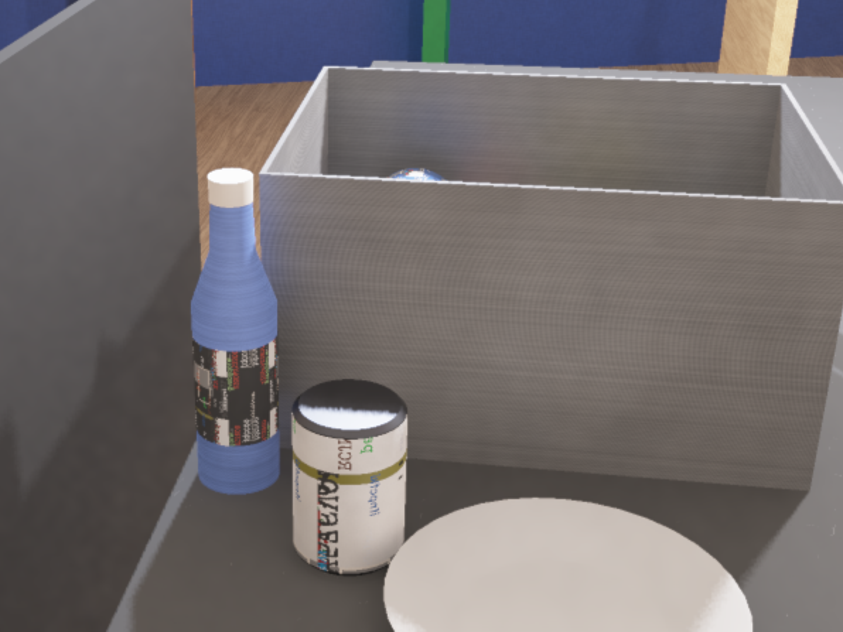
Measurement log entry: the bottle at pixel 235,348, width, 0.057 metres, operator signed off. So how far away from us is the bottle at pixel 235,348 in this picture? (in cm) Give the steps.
Actual span = 5.7 cm (given)
Edges: (193, 332), (276, 330)
Span in the image = sqrt((276 - 193)**2 + (332 - 330)**2) = 83 px
Focal length ~ 1310 px
Depth = focal length * actual span / span in the image = 1310 * 5.7 / 83 = 90.0 cm
